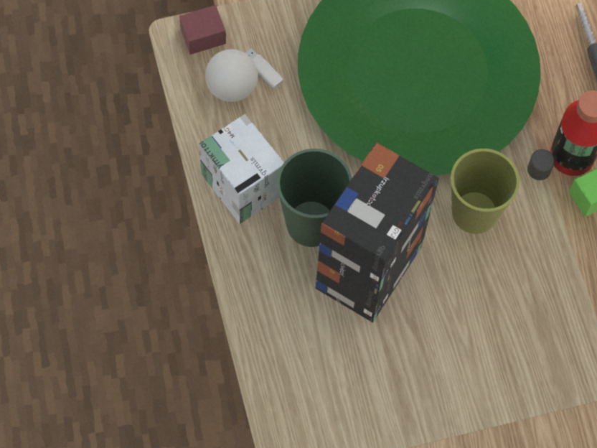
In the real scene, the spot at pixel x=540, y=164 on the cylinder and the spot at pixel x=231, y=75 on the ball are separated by 0.34 meters, point to point.
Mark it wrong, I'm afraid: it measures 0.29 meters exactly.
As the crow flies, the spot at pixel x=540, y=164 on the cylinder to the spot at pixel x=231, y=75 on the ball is 0.29 meters.
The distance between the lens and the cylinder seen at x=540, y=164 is 1.5 meters.
